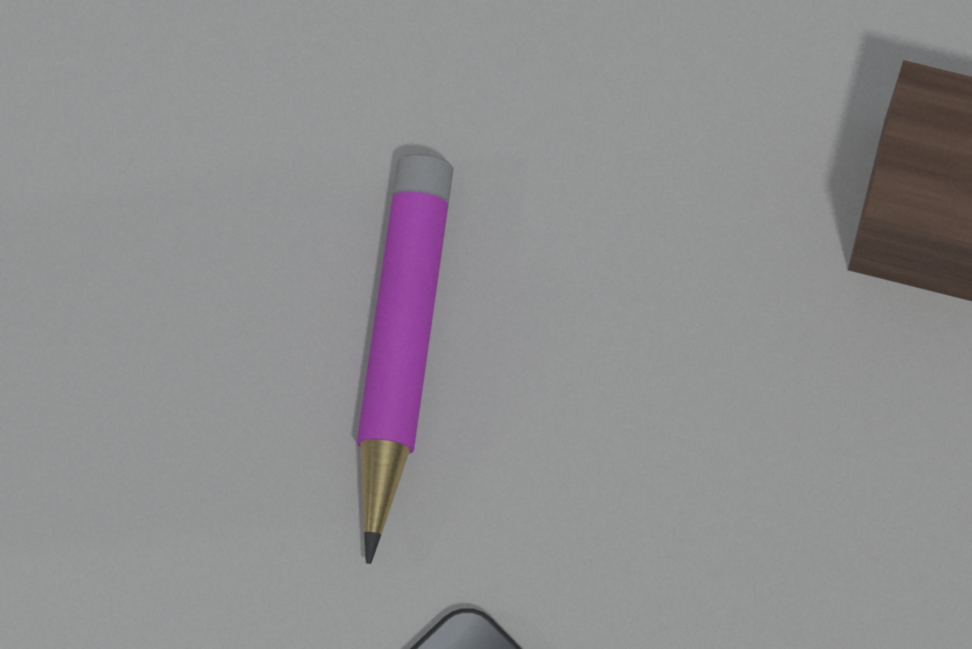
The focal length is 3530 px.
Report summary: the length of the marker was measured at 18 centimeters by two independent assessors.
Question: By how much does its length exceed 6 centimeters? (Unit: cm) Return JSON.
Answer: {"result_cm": 12}

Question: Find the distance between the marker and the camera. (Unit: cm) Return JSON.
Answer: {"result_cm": 150.1}

